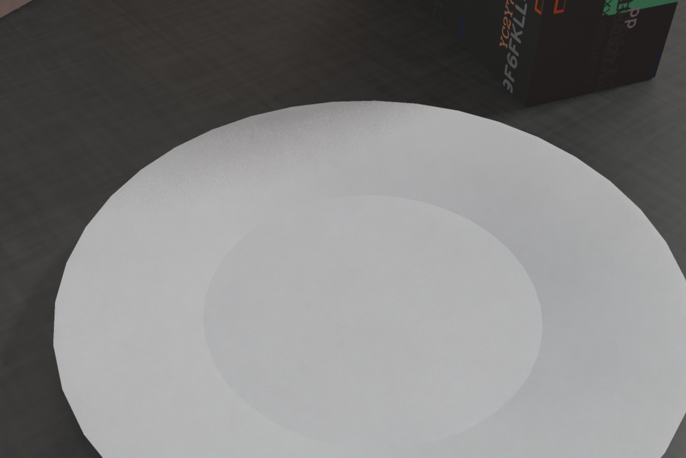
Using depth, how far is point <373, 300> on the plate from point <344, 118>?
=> 7.4 cm
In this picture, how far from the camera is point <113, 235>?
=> 22.4 cm
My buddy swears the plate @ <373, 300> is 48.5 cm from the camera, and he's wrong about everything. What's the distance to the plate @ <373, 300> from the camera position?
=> 22.1 cm
